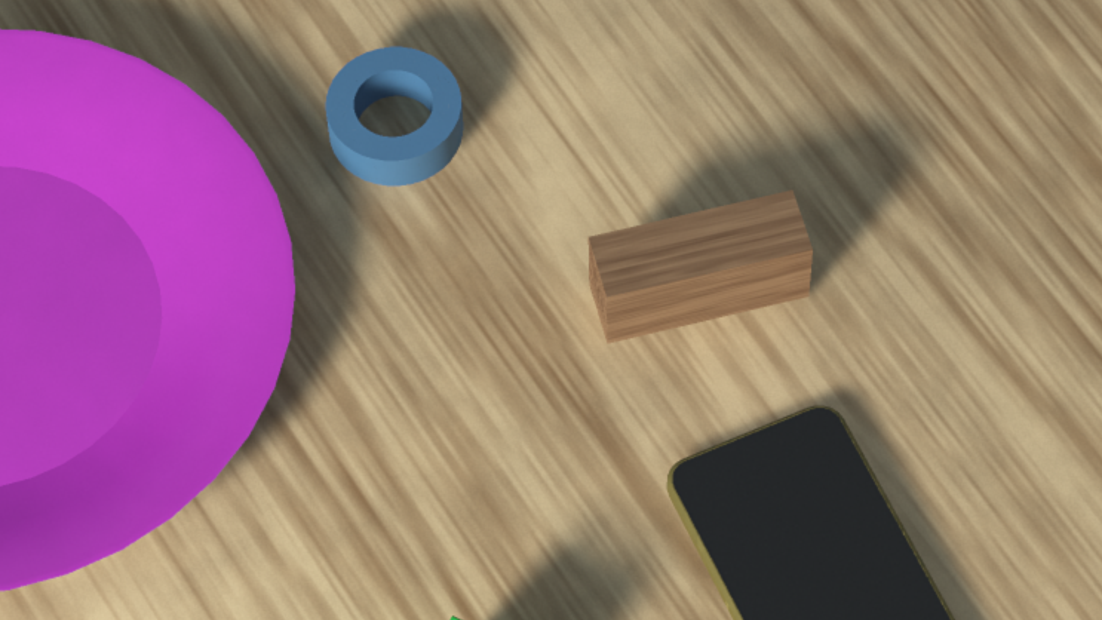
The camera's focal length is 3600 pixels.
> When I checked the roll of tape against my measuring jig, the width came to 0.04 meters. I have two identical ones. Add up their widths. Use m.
0.08 meters.
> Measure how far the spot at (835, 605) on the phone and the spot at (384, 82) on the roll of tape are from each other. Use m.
Around 0.22 meters.
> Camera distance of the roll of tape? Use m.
Around 1.08 meters.
